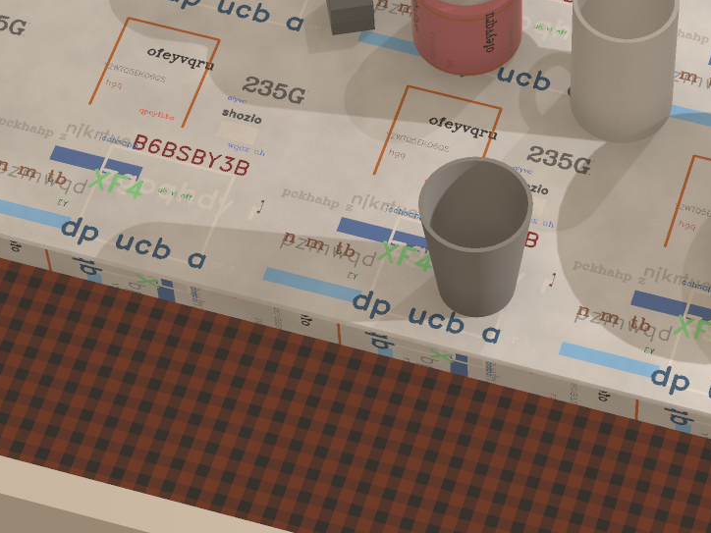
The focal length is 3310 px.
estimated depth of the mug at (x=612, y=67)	2.14 m.
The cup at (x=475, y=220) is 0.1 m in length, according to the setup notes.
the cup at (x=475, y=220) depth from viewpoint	2.06 m.
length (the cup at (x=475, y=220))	0.1 m.
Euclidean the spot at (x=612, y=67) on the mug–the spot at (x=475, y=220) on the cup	0.13 m.
